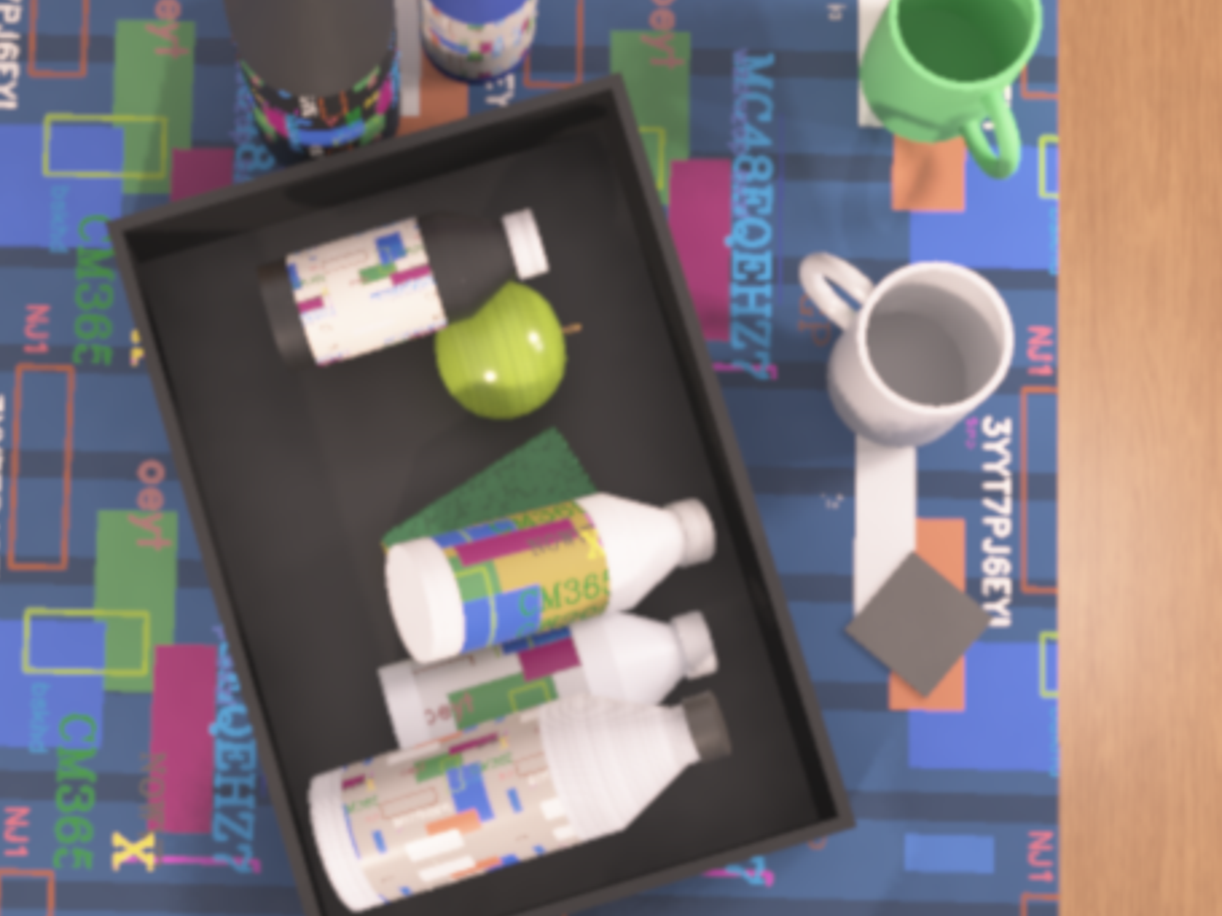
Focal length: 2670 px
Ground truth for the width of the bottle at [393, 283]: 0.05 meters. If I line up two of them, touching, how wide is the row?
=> It works out to 0.1 meters.
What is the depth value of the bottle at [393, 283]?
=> Along the camera's viewing axis, the bottle at [393, 283] is 1.18 meters out.
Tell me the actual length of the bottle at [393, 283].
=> Along its longest axis, the bottle at [393, 283] measures 0.12 meters.
